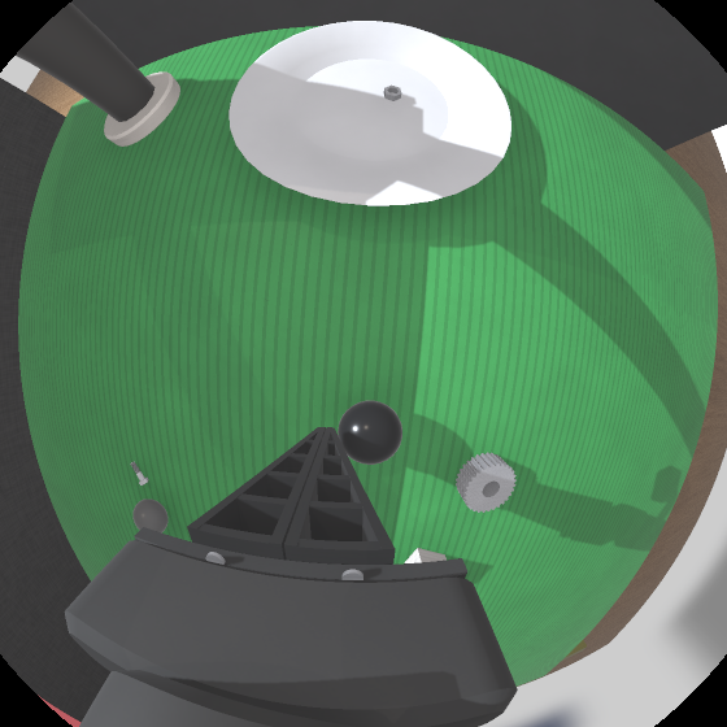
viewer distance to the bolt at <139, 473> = 7.8 inches
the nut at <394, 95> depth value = 6.2 inches
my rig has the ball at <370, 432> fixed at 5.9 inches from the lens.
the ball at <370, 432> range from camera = 5.9 inches
